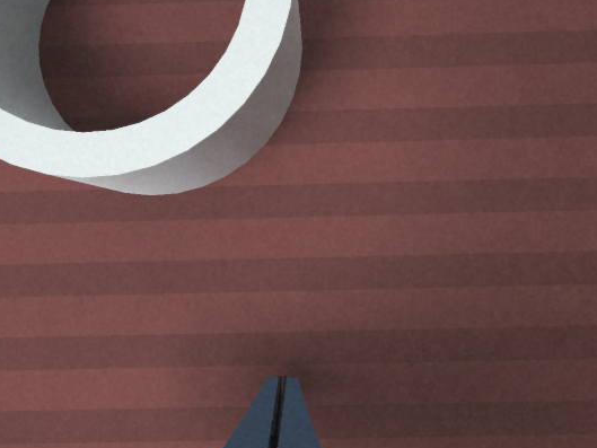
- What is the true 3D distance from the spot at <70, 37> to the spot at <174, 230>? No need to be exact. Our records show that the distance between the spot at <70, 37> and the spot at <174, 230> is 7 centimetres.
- I get 7 centimetres.
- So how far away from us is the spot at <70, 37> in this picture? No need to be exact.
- 17 centimetres.
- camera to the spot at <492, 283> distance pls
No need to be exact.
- The camera is 16 centimetres from the spot at <492, 283>.
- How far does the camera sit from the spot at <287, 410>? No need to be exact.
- The depth is 14 centimetres.
